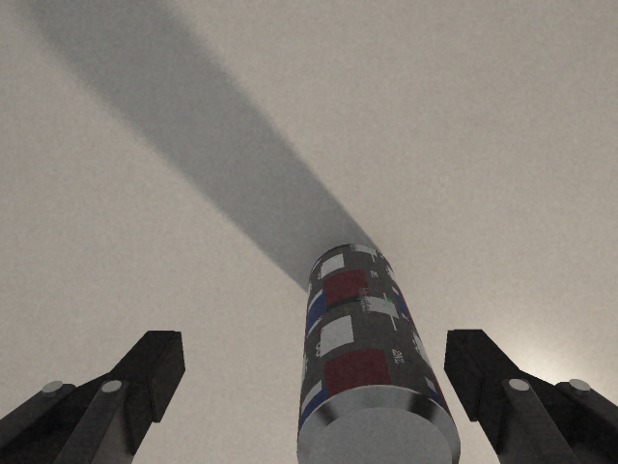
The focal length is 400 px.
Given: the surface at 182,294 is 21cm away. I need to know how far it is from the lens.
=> 21cm.
